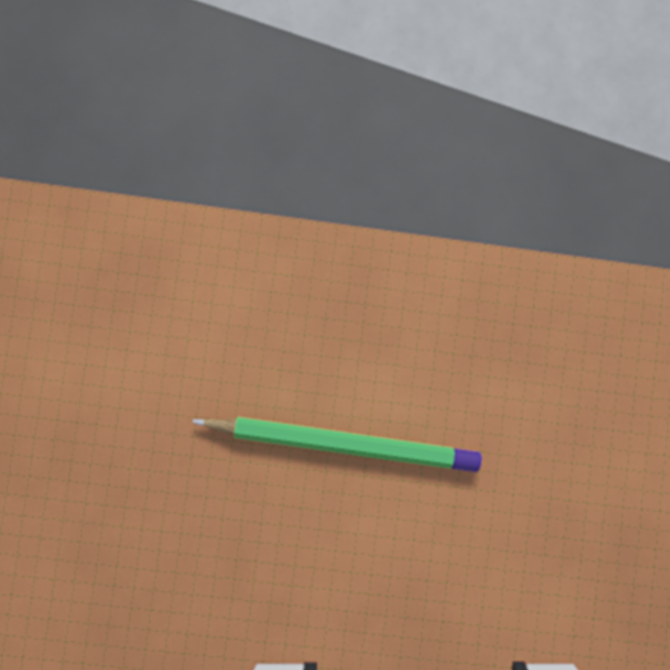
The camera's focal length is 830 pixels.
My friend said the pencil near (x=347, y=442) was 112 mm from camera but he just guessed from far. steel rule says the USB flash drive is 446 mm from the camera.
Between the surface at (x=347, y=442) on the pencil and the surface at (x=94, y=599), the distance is 143 mm.
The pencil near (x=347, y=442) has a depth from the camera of 403 mm.
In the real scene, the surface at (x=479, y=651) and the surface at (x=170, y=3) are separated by 360 mm, point to point.
